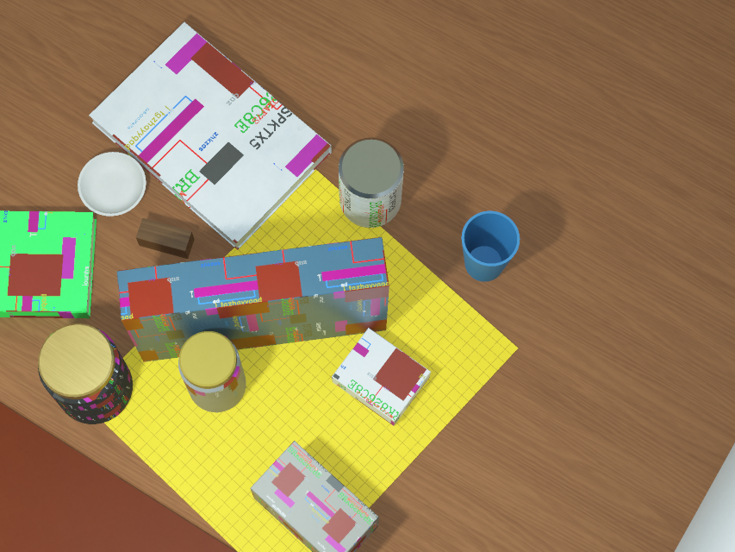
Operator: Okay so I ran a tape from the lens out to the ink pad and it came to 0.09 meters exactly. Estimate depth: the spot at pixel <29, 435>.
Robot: 2.56 meters
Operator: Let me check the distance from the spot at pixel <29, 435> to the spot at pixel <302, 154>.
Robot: 0.93 meters
